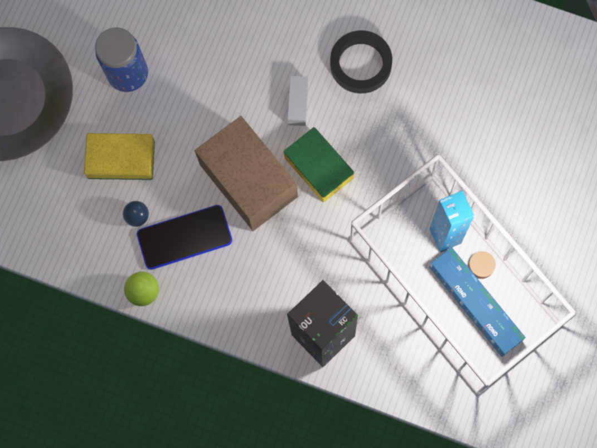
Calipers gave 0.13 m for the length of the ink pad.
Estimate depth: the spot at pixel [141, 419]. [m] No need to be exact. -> 2.5 m.
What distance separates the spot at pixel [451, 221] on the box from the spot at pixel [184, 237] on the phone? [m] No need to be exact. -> 0.5 m.
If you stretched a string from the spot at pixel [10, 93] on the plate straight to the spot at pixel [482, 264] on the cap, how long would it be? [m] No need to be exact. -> 0.9 m.
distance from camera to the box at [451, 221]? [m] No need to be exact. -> 1.7 m.
